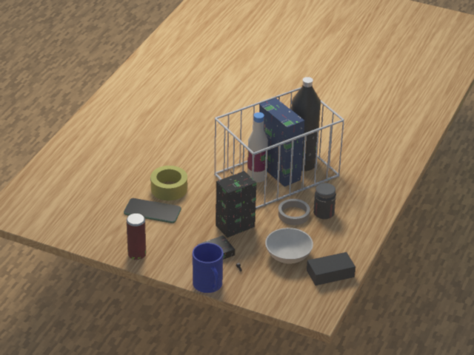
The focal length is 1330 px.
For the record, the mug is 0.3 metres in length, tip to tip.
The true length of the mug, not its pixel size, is 0.3 metres.
